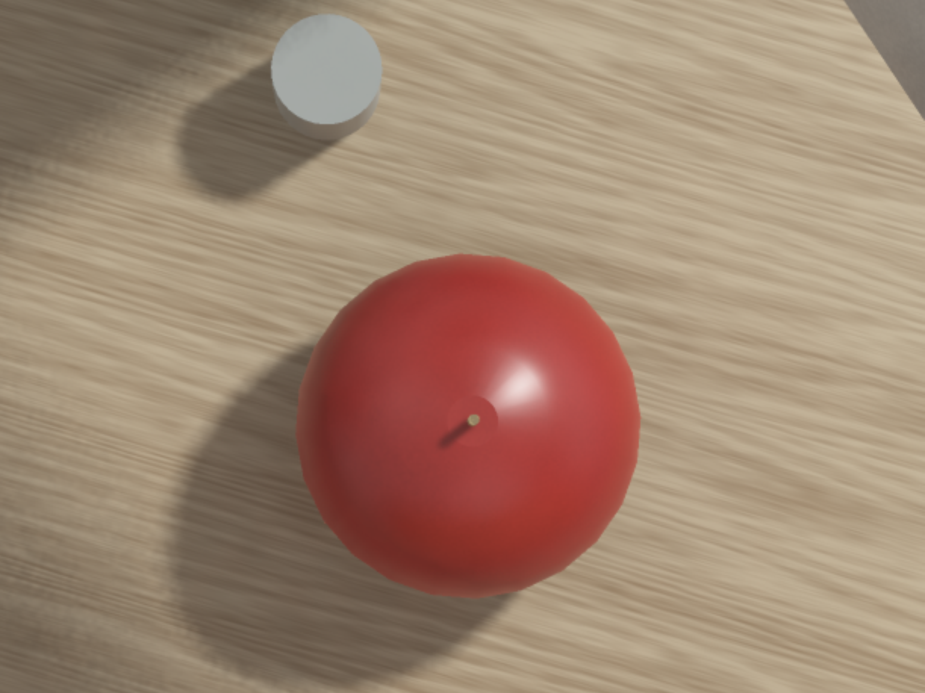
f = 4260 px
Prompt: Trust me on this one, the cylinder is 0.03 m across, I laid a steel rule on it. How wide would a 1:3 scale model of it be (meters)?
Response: 0.01 m.

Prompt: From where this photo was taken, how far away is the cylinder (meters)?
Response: 1.19 m.

